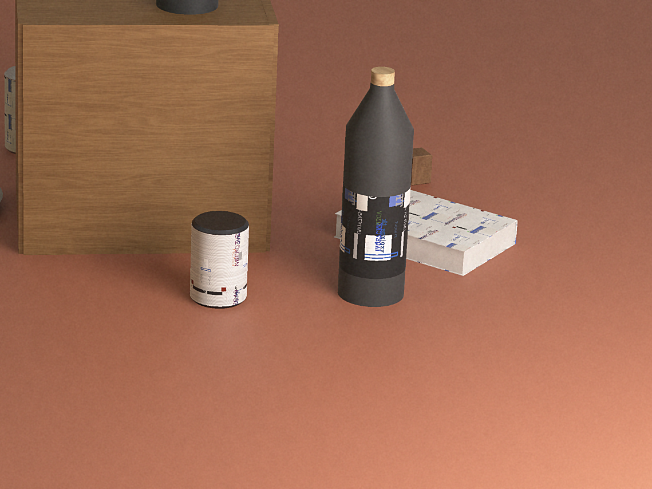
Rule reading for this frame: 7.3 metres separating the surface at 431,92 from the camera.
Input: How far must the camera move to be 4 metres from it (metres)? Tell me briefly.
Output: That would be 3.3 metres.
